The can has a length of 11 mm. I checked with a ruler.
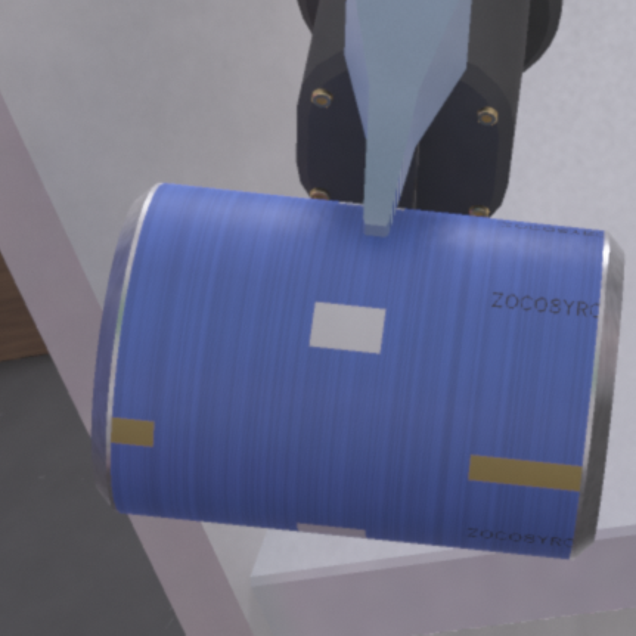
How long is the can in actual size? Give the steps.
11 mm can't be right, so I'll go by the picture.
Depth ≈ 54.8 cm
Edges: (97, 343), (612, 397)
Span in the image = √((612 − 97)² + (397 − 343)²) = 518 px
Focal length ≈ 2590 px
True span = depth × span in the image / focal length = 54.8 × 518 / 2590 = 11.0 cm
